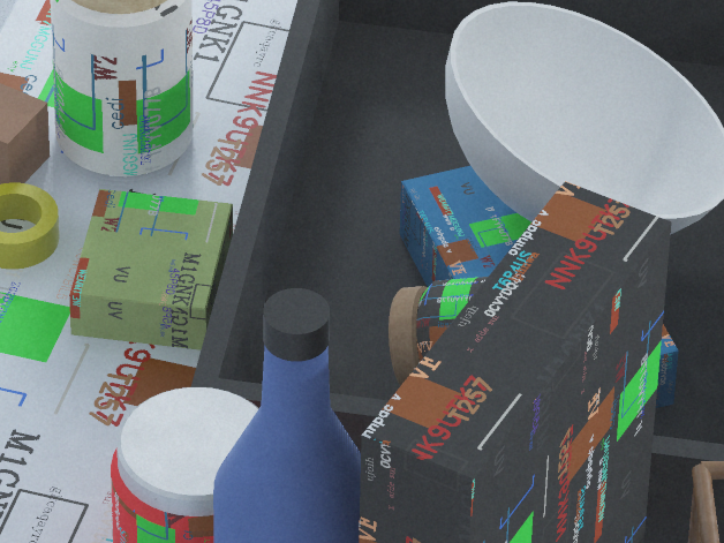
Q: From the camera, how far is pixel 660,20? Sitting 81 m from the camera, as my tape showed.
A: I think there's been a mix-up: it looks like 2.6 m, not 81 m.
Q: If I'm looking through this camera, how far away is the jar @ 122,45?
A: 2.47 m
